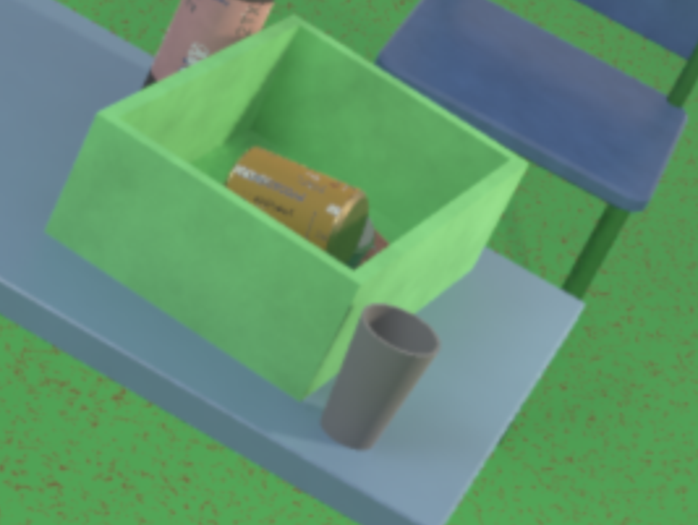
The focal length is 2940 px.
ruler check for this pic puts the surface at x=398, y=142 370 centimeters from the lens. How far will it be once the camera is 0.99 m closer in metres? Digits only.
2.71
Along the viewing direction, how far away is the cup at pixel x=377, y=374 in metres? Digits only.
3.18
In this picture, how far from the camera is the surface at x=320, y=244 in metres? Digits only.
3.37
